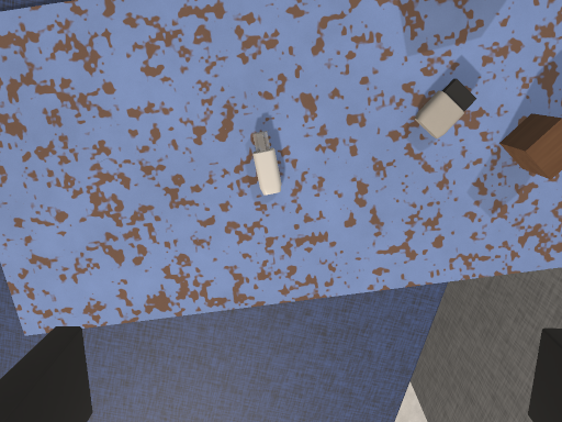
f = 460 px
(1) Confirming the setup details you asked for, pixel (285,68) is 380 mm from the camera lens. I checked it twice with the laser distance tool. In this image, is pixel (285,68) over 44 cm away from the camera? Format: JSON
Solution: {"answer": false}
